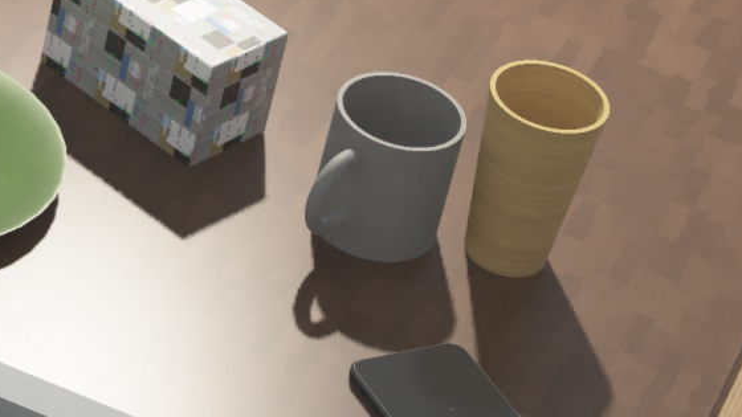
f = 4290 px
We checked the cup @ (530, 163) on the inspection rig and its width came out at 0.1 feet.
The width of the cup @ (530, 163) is 0.1 feet.
